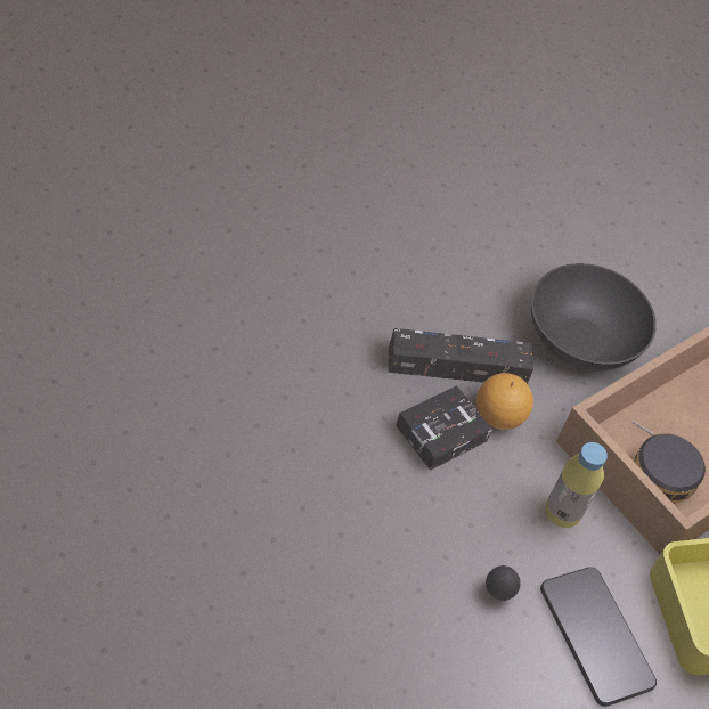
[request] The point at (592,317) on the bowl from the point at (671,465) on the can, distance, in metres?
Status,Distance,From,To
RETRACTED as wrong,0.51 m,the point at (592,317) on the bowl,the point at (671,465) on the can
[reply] 0.26
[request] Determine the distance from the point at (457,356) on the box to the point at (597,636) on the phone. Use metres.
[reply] 0.39
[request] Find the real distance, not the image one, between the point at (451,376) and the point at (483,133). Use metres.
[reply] 0.47
